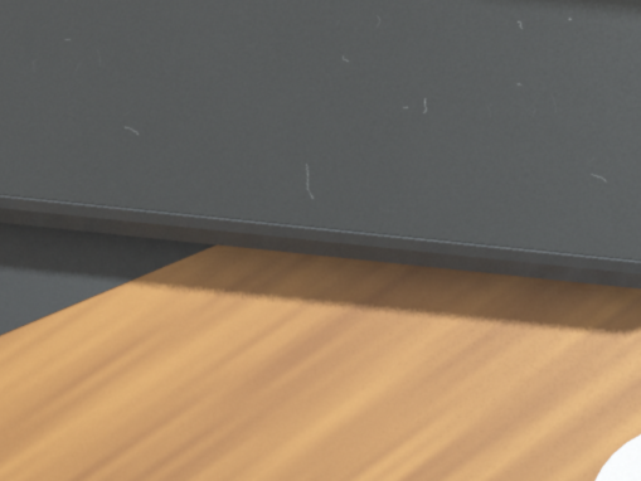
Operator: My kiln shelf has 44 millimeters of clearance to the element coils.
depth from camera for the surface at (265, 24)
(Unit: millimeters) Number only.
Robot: 408
